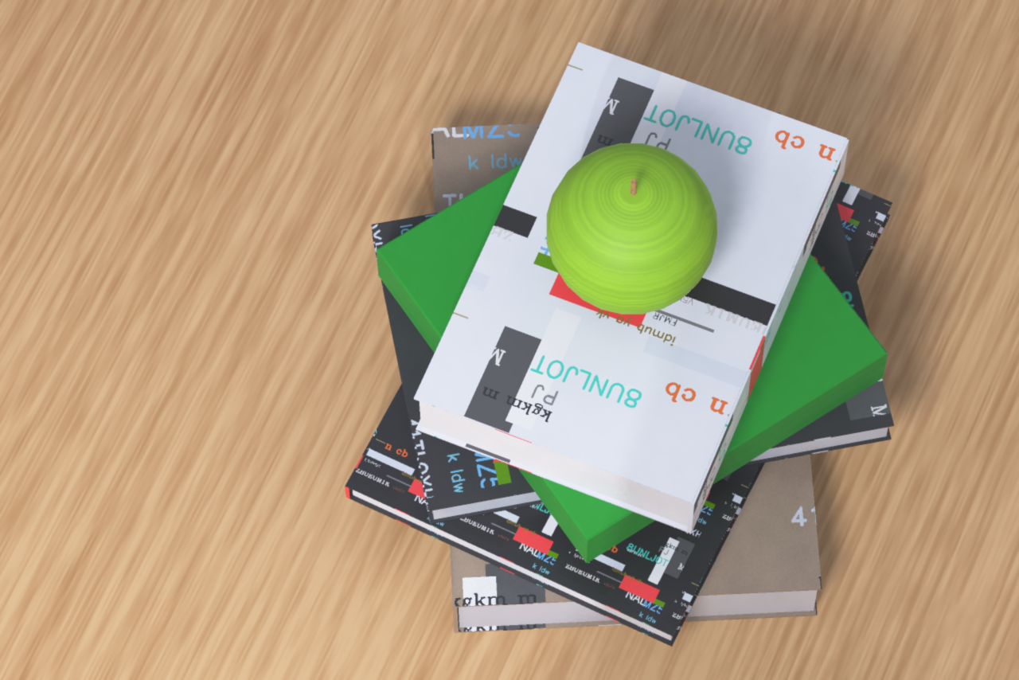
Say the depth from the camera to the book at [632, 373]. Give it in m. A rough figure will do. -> 1.7
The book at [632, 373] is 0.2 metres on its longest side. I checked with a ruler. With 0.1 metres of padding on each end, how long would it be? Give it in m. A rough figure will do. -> 0.4
